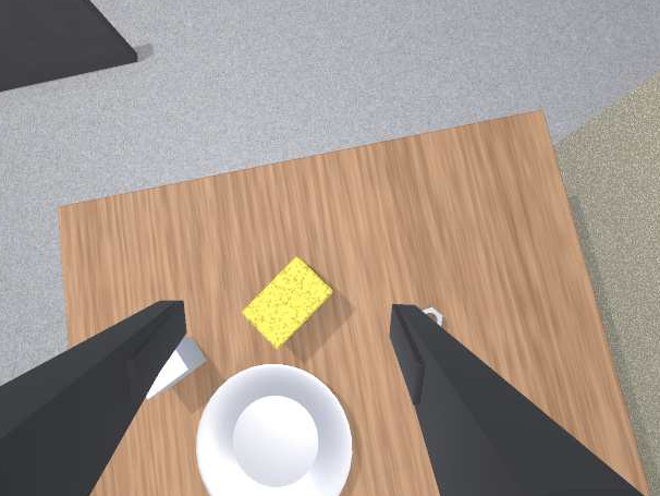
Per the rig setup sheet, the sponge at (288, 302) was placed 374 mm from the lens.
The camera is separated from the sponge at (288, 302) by 374 mm.
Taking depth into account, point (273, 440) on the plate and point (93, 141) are 1294 mm apart.
